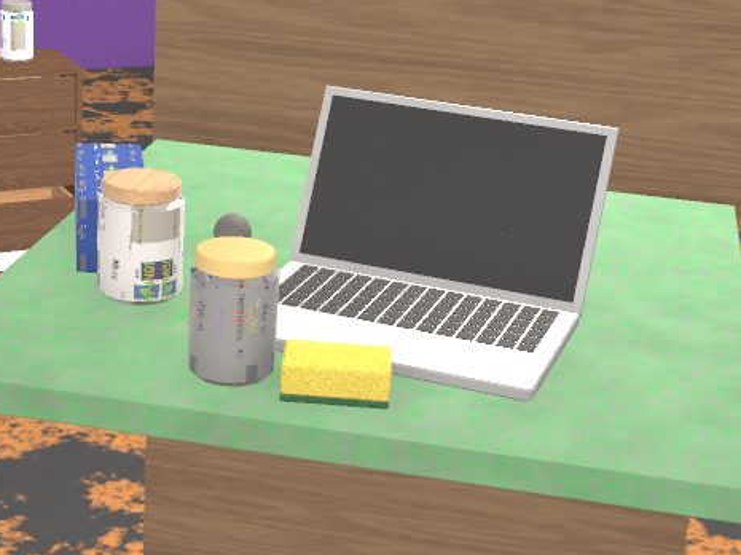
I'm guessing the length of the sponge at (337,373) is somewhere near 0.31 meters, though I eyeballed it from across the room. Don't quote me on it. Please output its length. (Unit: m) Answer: About 0.09 meters.
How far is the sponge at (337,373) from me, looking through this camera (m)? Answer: About 1.31 meters.
